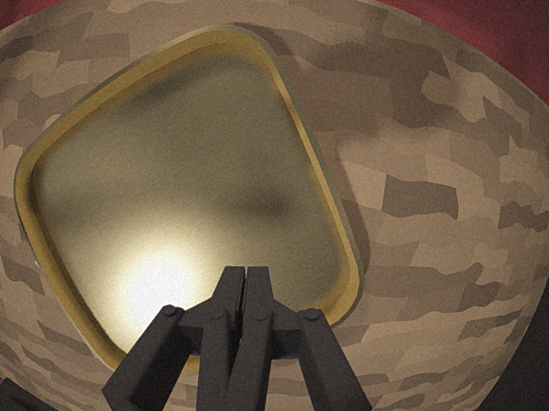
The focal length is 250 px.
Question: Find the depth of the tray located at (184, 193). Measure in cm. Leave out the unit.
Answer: 18.5

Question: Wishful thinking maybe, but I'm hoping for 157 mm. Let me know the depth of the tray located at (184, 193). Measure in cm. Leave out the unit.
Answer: 18.5

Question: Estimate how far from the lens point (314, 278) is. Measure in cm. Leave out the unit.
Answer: 20.4

